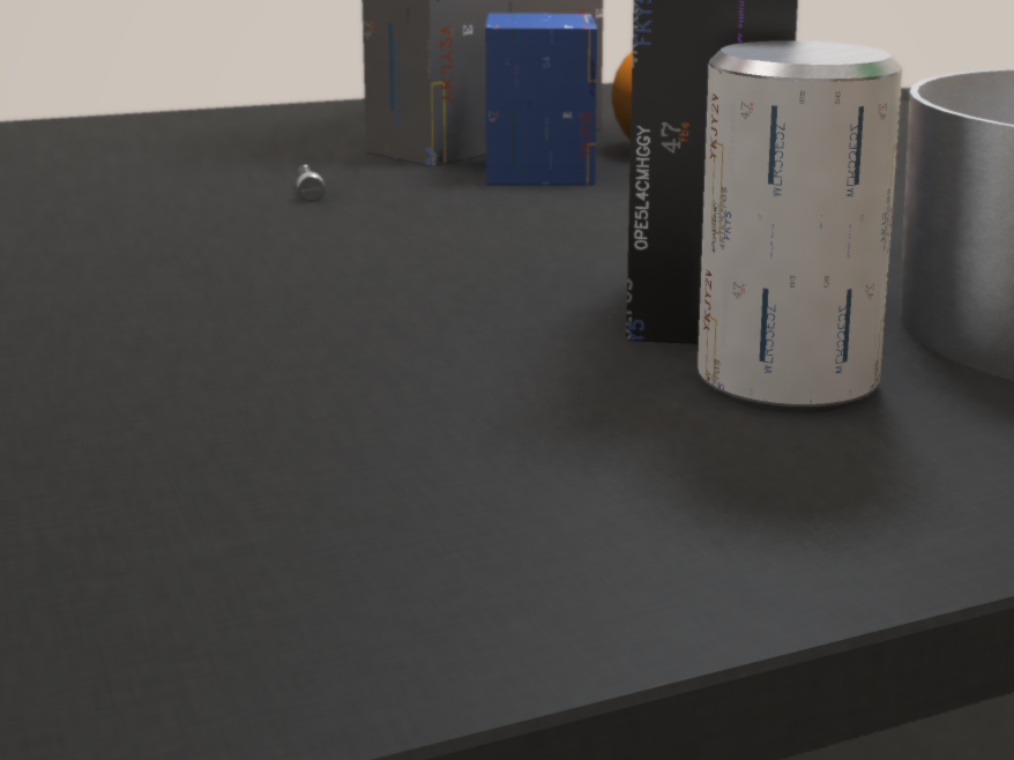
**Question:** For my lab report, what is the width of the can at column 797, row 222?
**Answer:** 0.064 m

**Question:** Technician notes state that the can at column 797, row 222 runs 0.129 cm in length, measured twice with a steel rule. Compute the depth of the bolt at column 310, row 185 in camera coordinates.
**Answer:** 0.786 m

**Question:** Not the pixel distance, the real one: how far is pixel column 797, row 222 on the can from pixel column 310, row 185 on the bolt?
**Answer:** 0.375 m

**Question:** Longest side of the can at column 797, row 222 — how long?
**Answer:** It looks closer to 0.129 m, so I'd double-check that 0.129 cm.

